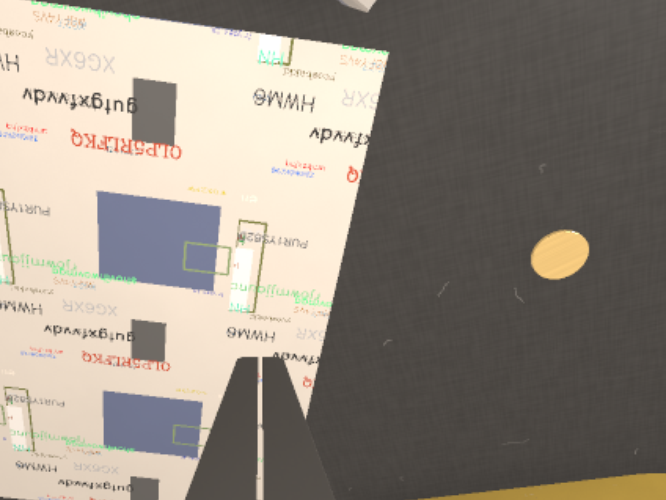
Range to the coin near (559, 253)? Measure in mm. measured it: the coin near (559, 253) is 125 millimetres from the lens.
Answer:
125 millimetres
